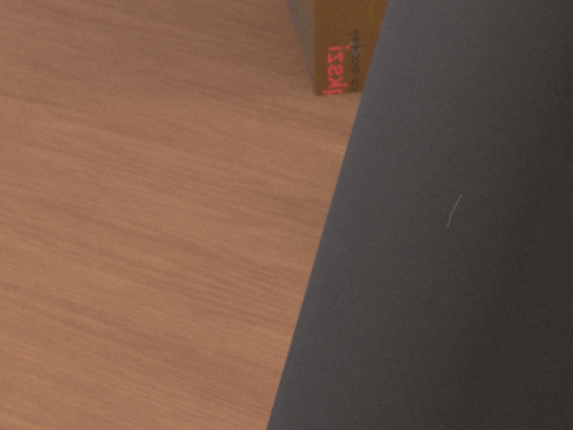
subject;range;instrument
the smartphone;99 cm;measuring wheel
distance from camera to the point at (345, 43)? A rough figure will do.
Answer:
I'd estimate 77 cm.
